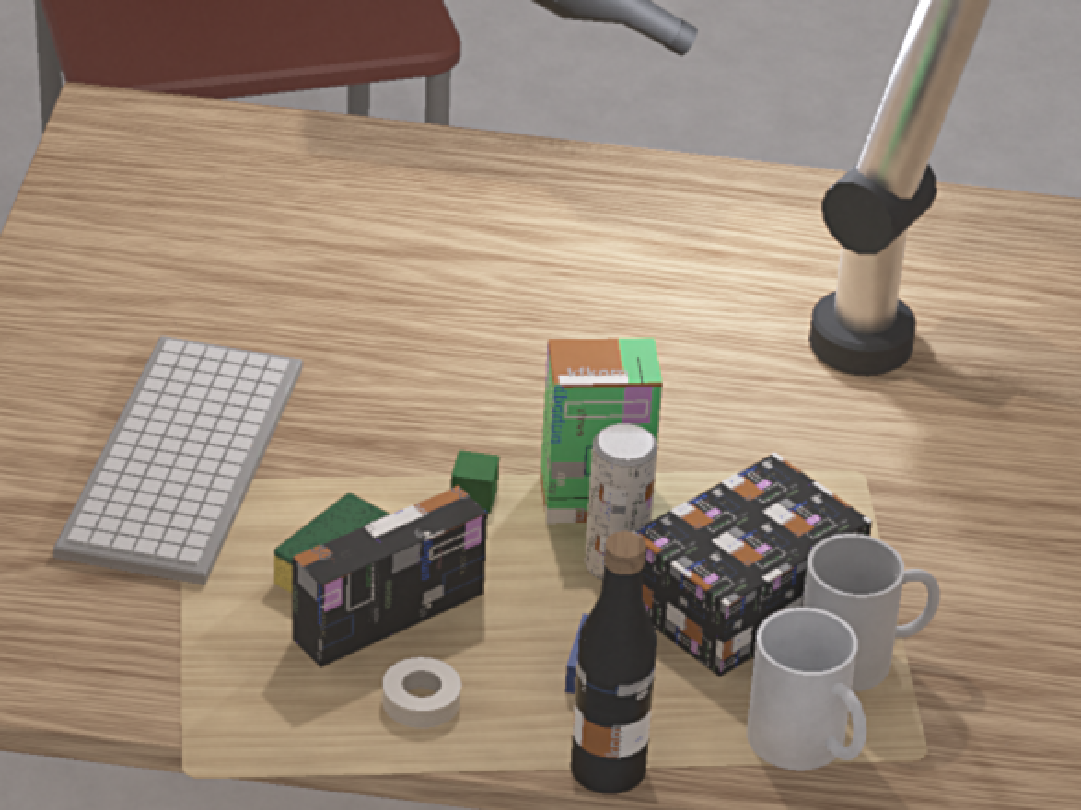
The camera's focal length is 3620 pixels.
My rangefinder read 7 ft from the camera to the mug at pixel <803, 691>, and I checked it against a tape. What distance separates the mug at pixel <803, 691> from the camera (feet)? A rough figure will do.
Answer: 7 ft from the camera.
